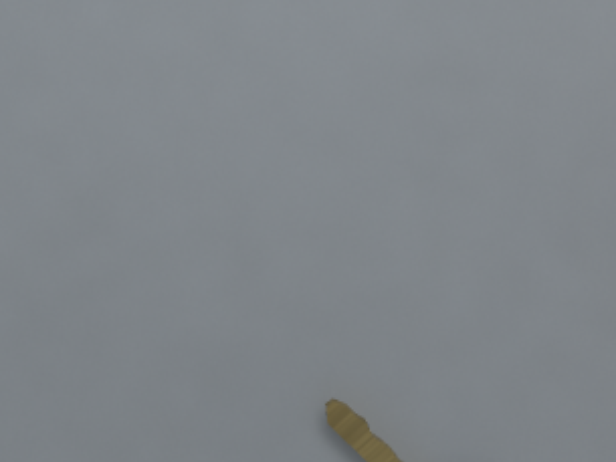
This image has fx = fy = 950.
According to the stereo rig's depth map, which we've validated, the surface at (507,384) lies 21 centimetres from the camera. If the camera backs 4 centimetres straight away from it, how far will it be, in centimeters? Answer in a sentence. It works out to 25 centimetres.
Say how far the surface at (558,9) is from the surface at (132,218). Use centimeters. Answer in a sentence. It comes to 9.7 centimetres.
